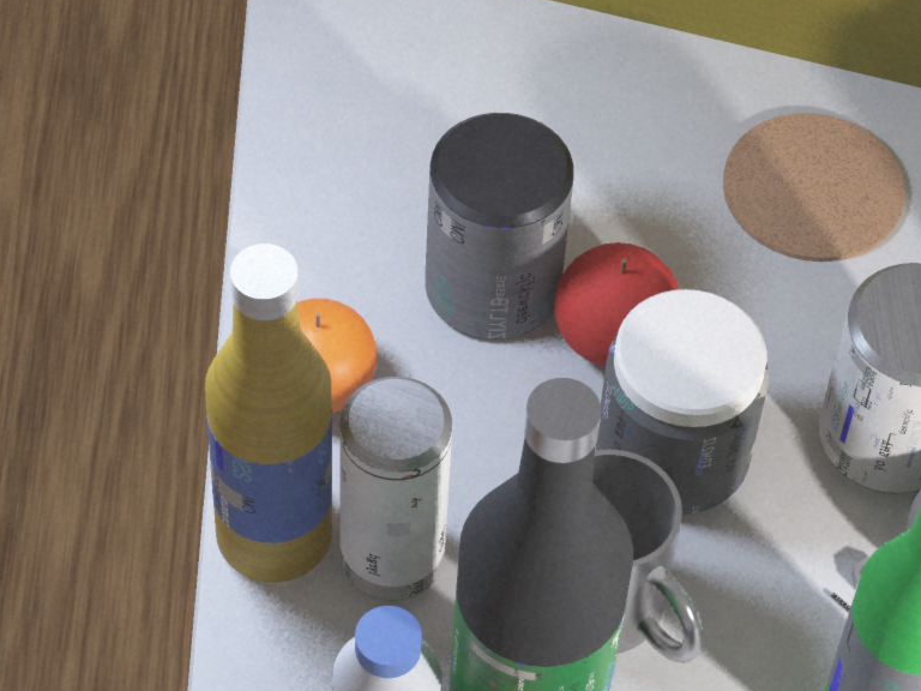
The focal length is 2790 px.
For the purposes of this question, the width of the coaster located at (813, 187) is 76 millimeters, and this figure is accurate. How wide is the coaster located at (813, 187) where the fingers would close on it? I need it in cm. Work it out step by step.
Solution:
Real size ≈ 7.6 cm (from the question)
No estimate is needed, so the answer is 7.6 cm.
